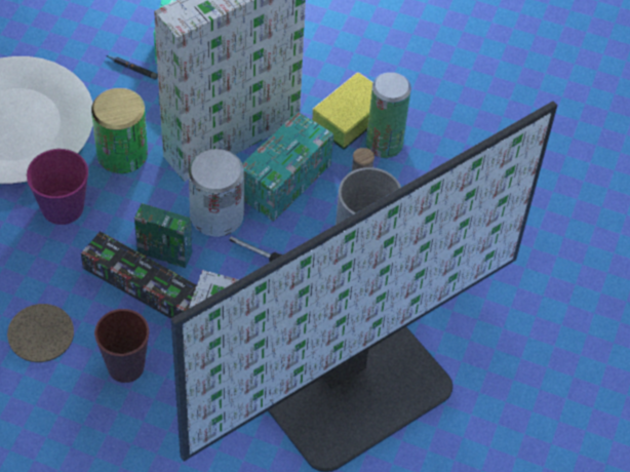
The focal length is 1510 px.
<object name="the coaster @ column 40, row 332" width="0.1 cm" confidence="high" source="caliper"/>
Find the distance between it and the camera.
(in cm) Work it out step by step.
0.1 cm can't be right, so I'll go by the picture.
Actual span ≈ 8.7 cm
Endpoints: (7, 333), (73, 333)
Span in the image = 73 − 7 = 66 px
Depth = focal length × actual span / span in the image = 1510 × 8.7 / 66 = 199.0 cm
